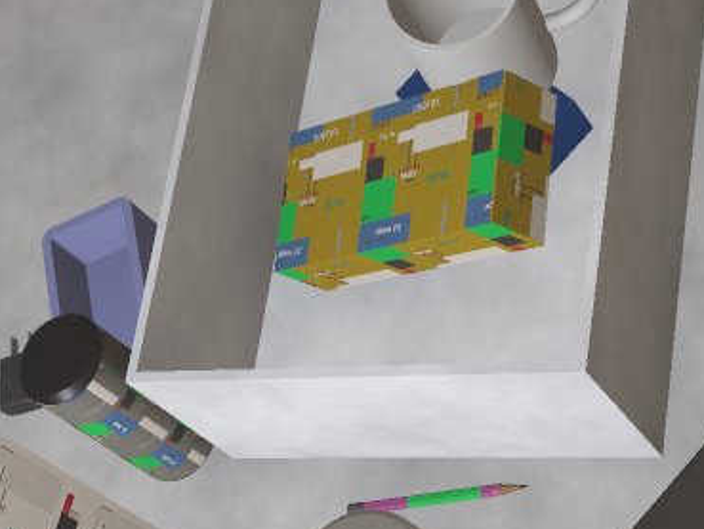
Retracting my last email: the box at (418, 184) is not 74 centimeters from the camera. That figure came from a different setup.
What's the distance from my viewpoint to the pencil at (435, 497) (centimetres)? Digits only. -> 109
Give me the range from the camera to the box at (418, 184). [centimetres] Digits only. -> 108
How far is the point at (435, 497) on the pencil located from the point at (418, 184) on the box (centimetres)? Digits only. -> 17
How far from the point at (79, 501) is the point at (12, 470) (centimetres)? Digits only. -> 6
